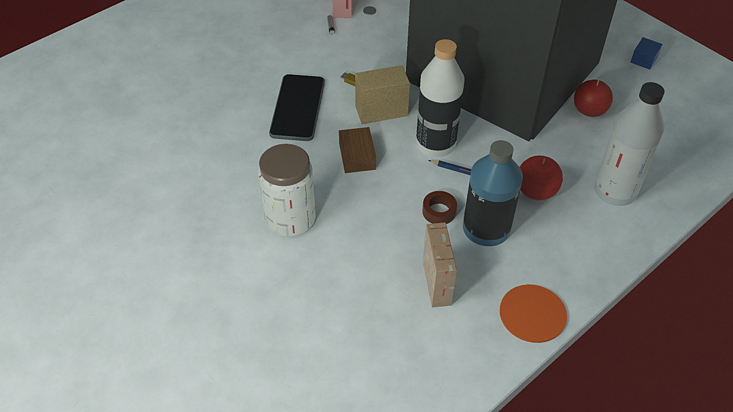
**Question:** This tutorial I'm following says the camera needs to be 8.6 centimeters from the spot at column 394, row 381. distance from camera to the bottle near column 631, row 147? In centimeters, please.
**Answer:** 112.5 centimeters

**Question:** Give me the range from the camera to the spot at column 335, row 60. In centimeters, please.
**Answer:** 142.4 centimeters

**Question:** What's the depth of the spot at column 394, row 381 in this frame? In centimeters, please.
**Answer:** 103.2 centimeters

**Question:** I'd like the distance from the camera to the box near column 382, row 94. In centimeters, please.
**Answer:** 128.5 centimeters

